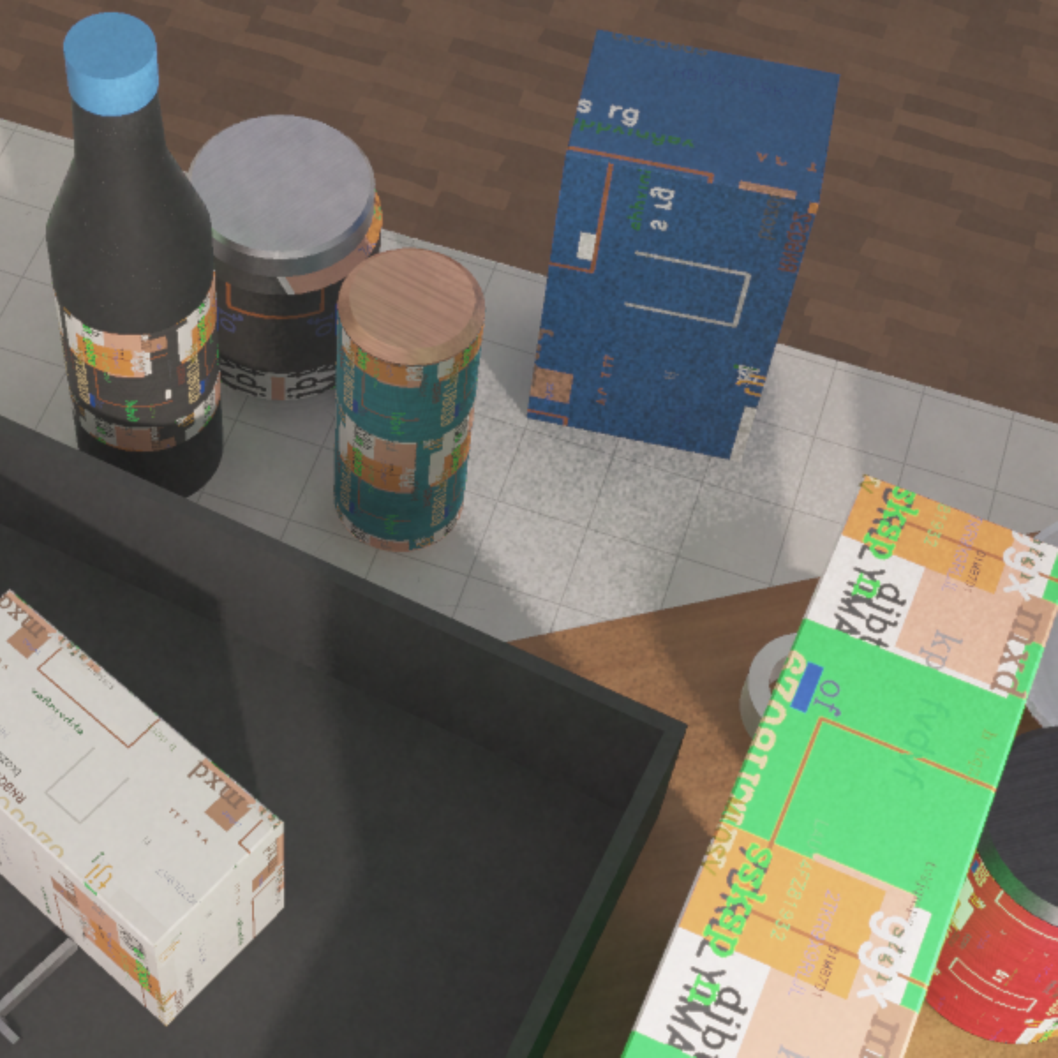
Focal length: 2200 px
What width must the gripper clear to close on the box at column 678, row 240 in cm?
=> about 9cm
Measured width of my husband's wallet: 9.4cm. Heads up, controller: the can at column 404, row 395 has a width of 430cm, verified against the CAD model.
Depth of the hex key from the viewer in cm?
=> about 77.6cm
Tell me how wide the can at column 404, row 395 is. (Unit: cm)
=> It looks closer to 5.1cm, so I'd double-check that 430cm.
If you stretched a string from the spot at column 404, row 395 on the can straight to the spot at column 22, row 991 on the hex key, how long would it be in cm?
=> about 25.1cm
